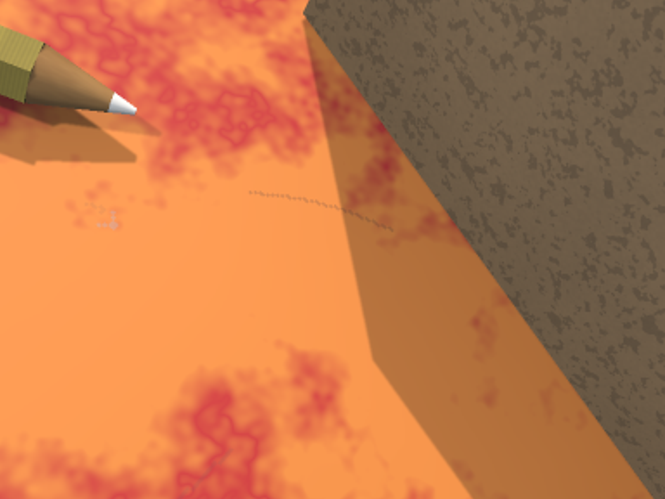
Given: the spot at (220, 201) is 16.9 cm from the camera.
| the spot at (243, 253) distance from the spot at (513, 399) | 6.5 cm |
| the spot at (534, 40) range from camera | 14.1 cm |
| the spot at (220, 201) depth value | 16.9 cm |
